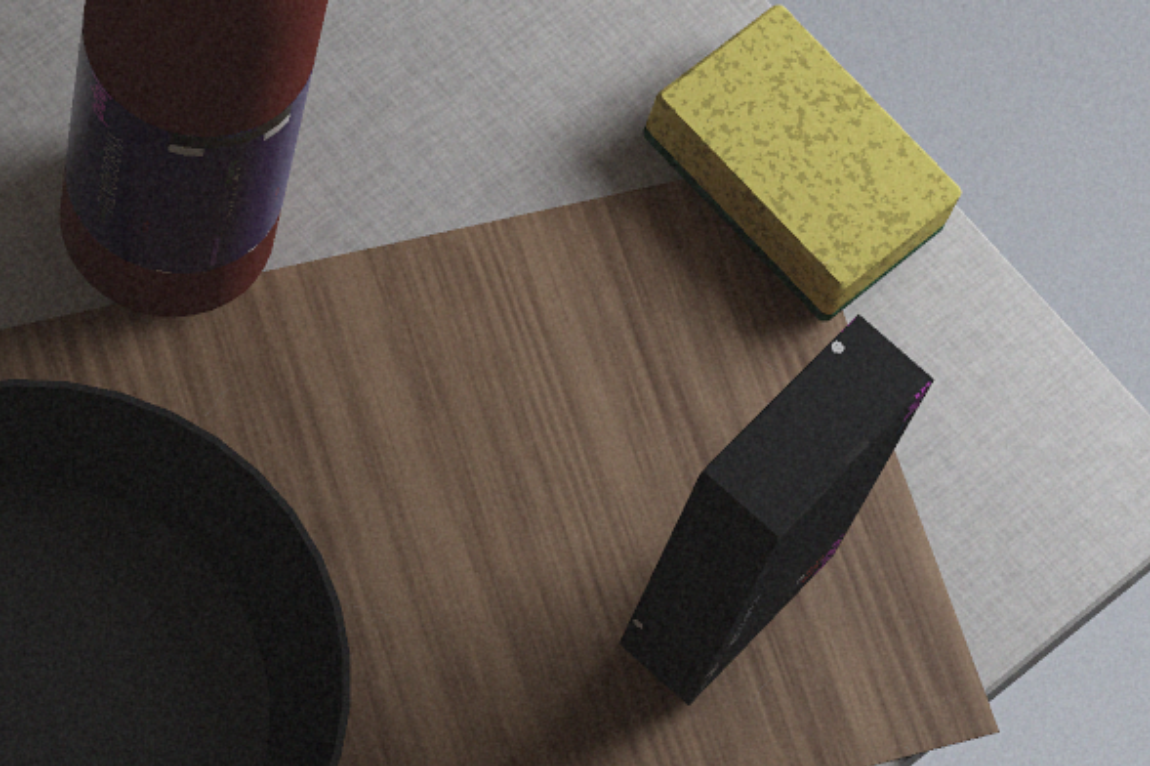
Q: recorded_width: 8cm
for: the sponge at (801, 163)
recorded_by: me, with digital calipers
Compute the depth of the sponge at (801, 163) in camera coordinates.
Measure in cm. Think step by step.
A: Physical span = 8.0 cm (given)
Edges: (730, 228), (867, 96)
Apparent span = sqrt((867 - 730)**2 + (228 - 96)**2) = 190 px
Focal length ~ 4320 px
Depth = focal length * physical span / apparent span = 4320 * 8.0 / 190 = 181.9 cm
